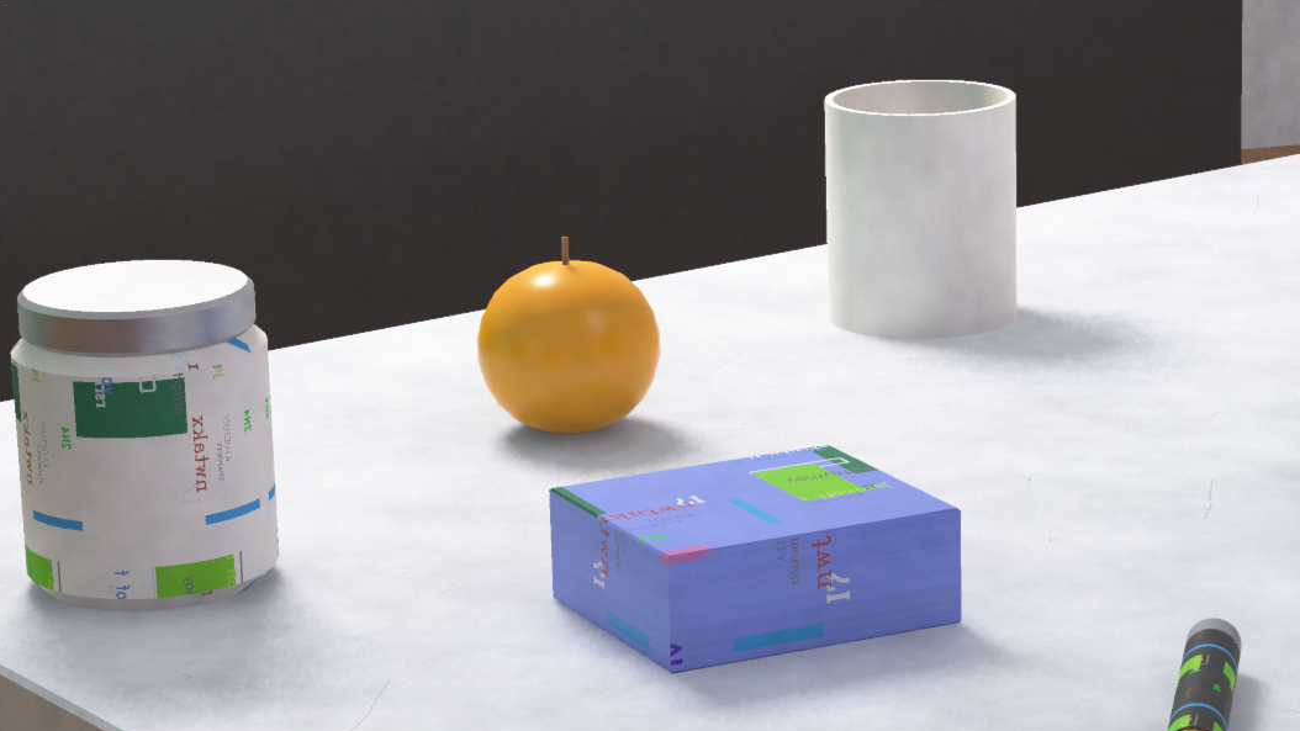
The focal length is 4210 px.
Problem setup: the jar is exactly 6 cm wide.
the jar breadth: 6 cm
